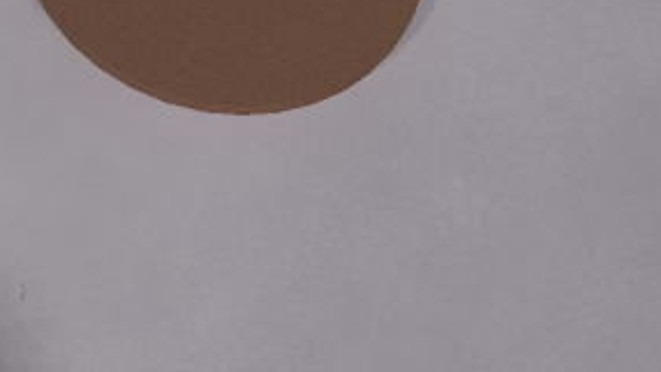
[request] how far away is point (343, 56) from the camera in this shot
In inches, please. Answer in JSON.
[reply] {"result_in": 9.6}
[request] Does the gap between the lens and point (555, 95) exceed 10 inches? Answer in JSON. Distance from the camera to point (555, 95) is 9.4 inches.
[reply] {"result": false}
